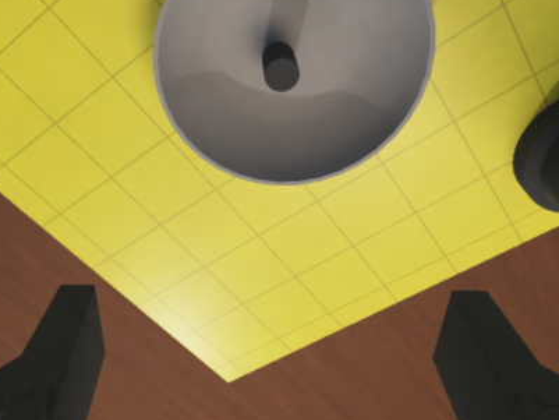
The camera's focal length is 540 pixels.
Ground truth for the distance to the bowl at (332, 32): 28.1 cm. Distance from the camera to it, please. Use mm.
281 millimetres
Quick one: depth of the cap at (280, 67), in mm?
~264 millimetres
